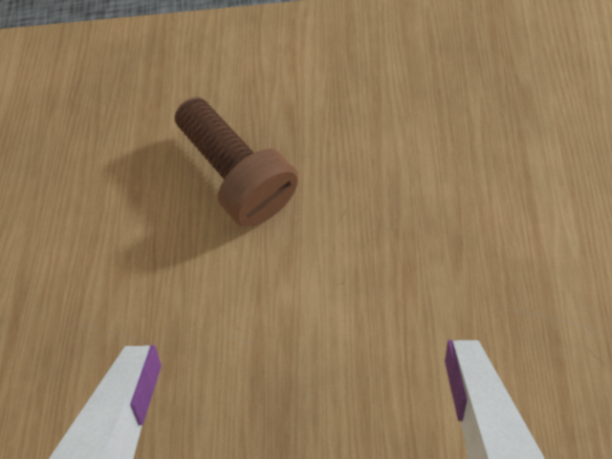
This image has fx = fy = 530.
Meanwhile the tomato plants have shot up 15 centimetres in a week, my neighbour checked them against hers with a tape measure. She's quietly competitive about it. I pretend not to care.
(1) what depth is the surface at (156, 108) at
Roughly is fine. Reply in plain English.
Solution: Seen from the camera, the surface at (156, 108) lies at a depth of 30 centimetres.
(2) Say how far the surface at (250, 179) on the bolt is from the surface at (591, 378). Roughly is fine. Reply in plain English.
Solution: Taking depth into account, the surface at (250, 179) on the bolt and the surface at (591, 378) are 17 centimetres apart.
